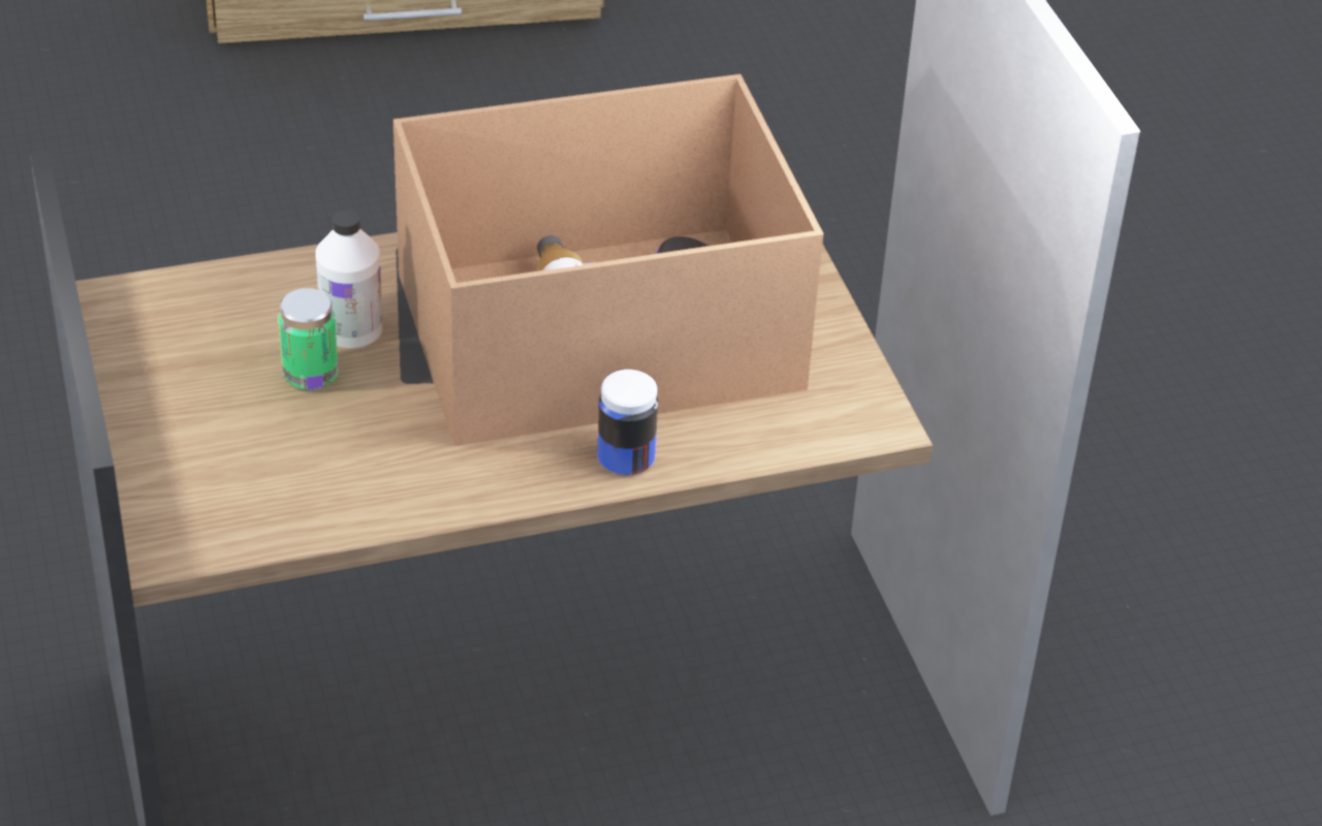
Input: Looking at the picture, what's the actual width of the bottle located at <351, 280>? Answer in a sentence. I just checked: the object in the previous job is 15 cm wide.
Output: The true width of the bottle located at <351, 280> is 7 cm.
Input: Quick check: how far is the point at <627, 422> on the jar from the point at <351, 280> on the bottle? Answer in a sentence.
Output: Going straight from the point at <627, 422> on the jar to the point at <351, 280> on the bottle covers 36 cm.
